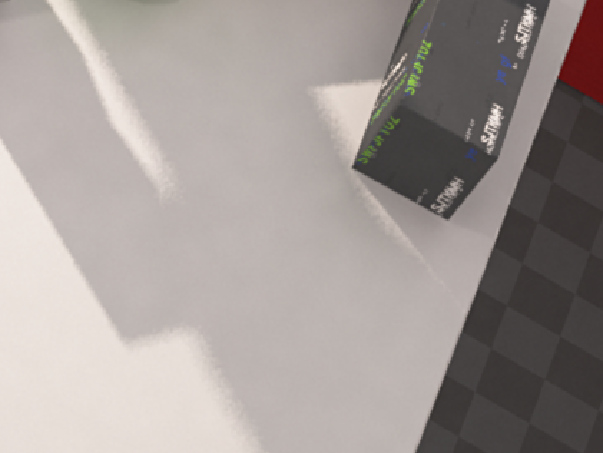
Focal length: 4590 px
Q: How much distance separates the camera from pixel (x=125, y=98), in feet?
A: about 9.2 feet
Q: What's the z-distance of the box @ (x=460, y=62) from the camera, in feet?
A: about 9.3 feet
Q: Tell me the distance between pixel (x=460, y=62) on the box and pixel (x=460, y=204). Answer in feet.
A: about 0.3 feet
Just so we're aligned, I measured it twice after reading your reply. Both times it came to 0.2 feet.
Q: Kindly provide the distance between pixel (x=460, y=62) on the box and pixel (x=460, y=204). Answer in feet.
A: 0.2 feet
